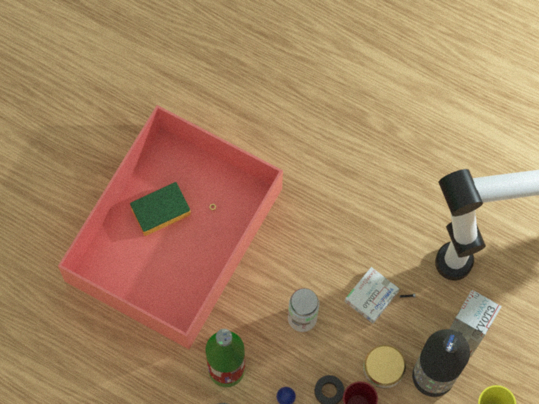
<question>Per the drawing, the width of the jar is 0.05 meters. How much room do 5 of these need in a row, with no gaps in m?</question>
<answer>0.25 meters.</answer>
